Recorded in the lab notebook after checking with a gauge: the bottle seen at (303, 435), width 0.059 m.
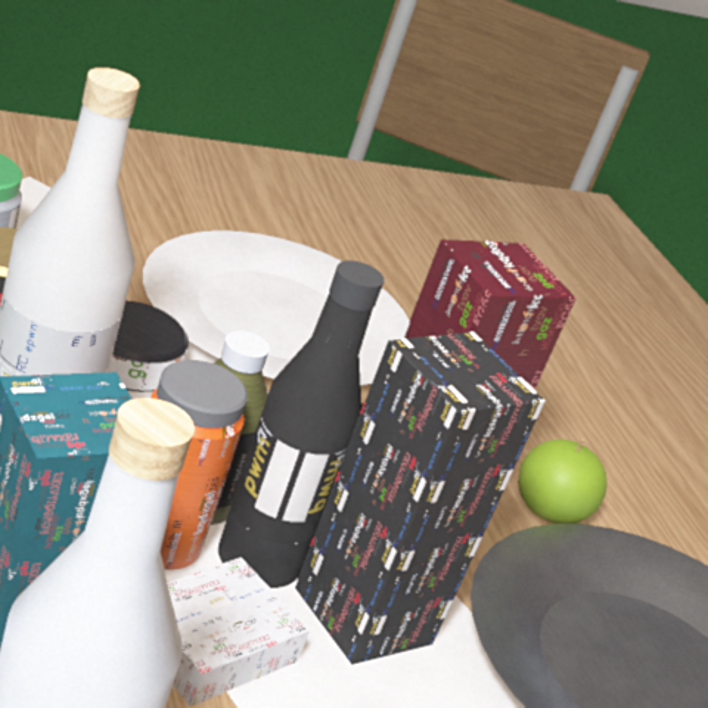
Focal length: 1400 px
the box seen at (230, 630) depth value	0.874 m.
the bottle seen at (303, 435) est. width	0.059 m.
